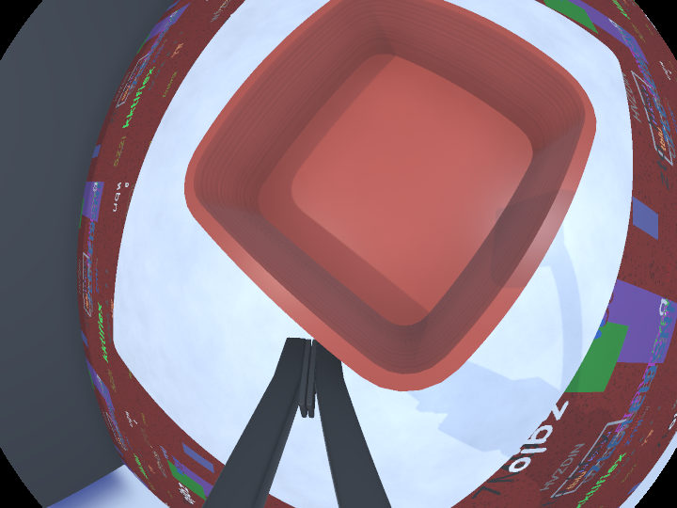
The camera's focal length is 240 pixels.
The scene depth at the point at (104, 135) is 23.8 cm.
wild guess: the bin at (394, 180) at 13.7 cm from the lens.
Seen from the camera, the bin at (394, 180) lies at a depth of 12.6 cm.
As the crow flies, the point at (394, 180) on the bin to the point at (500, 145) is 7 cm.
